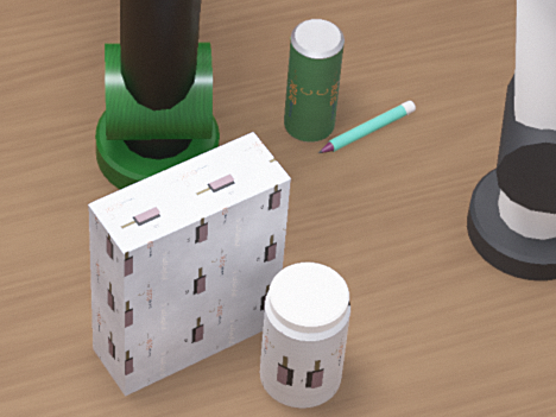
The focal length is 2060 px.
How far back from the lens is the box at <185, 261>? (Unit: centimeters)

181 cm.

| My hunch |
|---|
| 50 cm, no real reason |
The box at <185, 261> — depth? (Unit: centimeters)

181 cm.

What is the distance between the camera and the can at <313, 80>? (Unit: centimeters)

205 cm.

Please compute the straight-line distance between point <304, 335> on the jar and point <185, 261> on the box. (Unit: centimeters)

13 cm.

